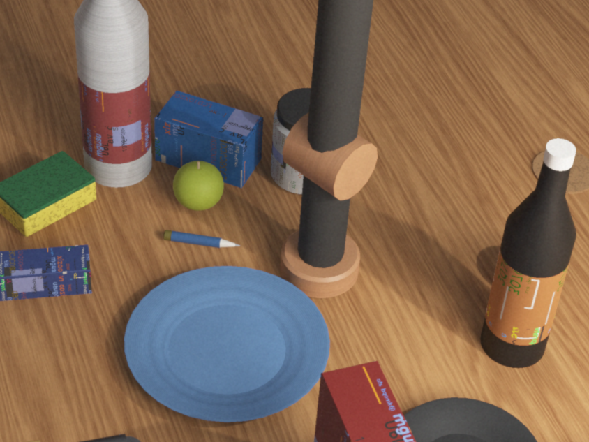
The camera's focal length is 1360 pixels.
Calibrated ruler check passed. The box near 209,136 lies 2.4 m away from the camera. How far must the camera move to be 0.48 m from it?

1.92 m

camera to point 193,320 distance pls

2.21 m

